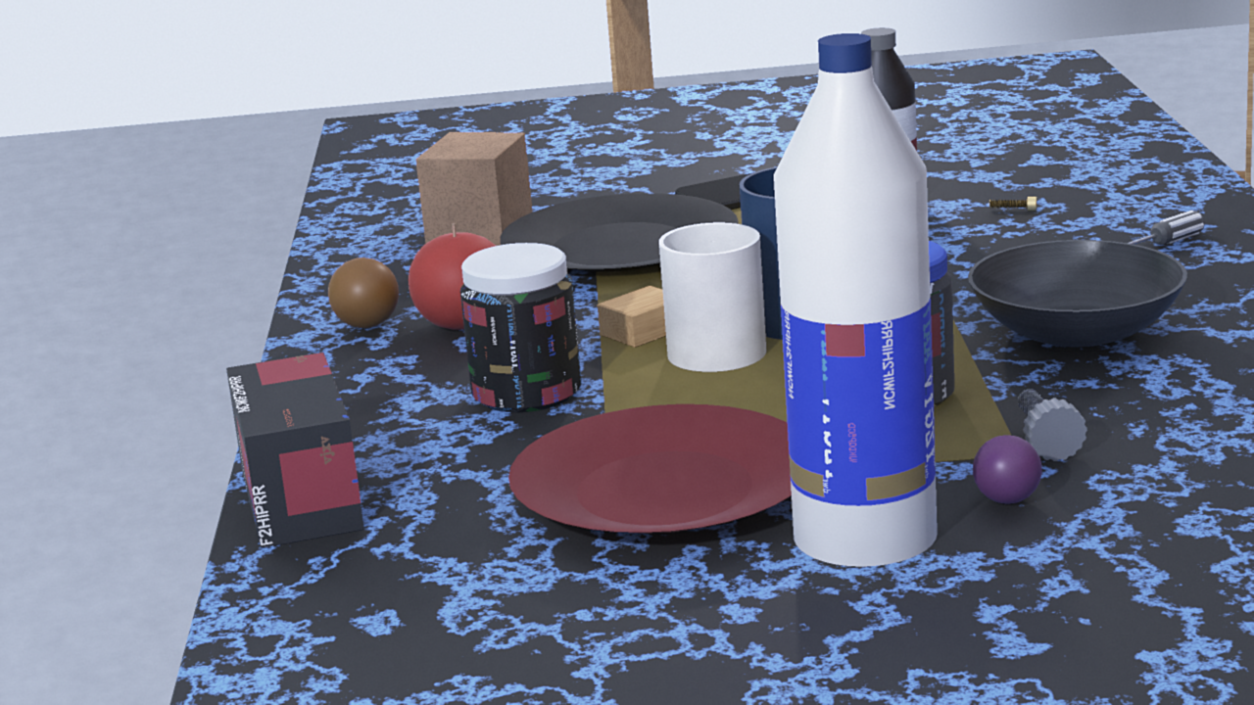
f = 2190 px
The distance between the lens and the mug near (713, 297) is 1.6 metres.
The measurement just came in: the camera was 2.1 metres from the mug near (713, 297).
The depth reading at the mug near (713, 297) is 2.1 metres.
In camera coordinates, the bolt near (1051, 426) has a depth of 1.9 metres.
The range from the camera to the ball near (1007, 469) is 1.8 metres.
